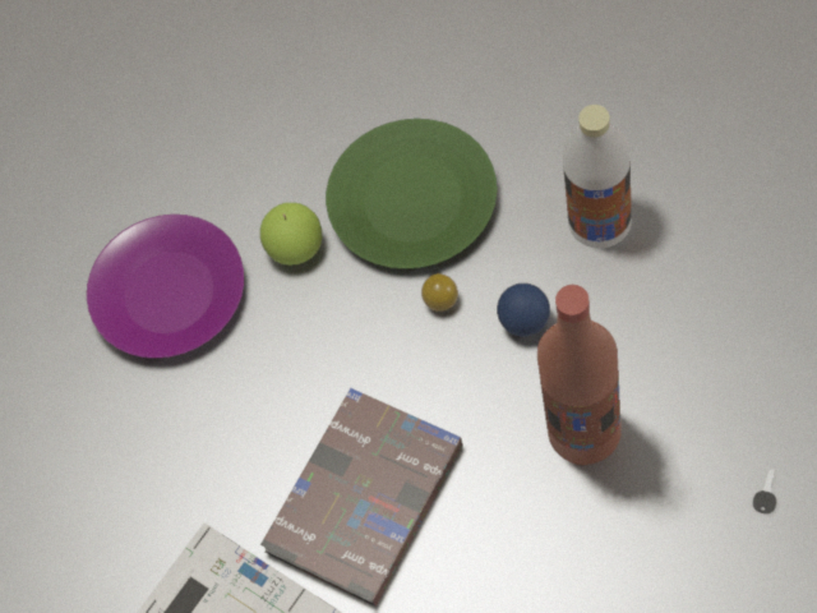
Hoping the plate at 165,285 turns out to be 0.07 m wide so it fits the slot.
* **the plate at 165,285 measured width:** 0.17 m
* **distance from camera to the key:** 1.77 m
